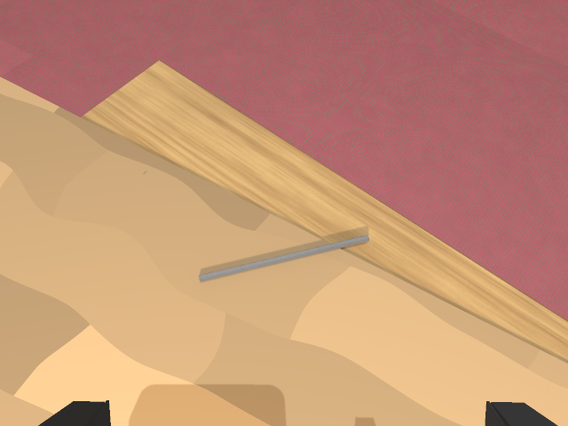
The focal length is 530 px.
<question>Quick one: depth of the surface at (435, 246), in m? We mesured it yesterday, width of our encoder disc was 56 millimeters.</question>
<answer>Roughly 0.266 m from the viewpoint.</answer>
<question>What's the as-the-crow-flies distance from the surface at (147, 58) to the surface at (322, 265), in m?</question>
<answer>I get 1.516 m.</answer>
